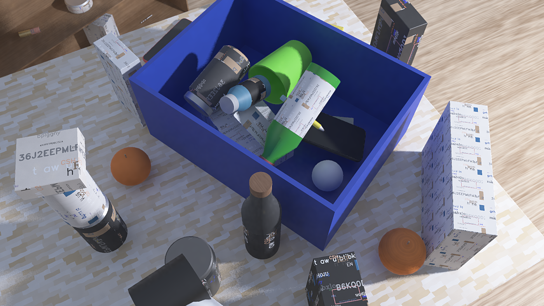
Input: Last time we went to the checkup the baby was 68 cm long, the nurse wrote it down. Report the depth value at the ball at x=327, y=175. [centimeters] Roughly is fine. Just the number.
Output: 83
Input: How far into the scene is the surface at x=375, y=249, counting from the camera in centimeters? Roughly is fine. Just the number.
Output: 82
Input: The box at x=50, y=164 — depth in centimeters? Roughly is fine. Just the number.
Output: 59
